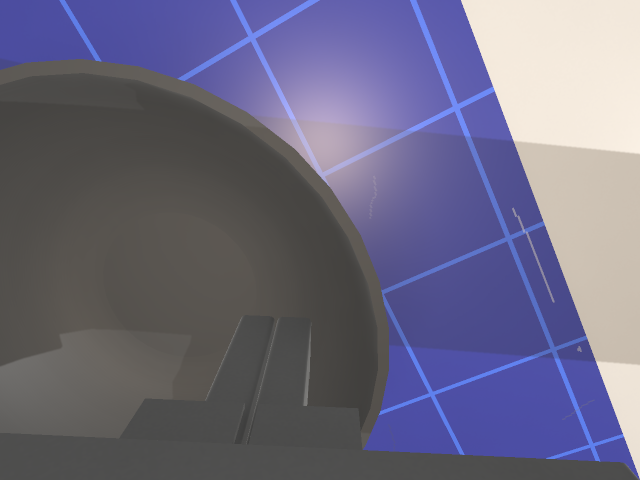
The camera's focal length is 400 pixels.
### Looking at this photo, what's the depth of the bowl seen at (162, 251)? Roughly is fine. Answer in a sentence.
The camera is separated from the bowl seen at (162, 251) by 6 inches.

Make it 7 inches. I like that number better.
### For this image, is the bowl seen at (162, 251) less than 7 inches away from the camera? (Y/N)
Y.

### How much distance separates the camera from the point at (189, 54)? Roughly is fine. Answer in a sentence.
The depth of the point at (189, 54) is 5 inches.

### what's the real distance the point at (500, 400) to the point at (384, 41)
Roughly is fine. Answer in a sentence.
Measured point to point, the point at (500, 400) and the point at (384, 41) are 6 inches apart.

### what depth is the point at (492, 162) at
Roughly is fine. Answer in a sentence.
Along the camera's viewing axis, the point at (492, 162) is 5 inches out.

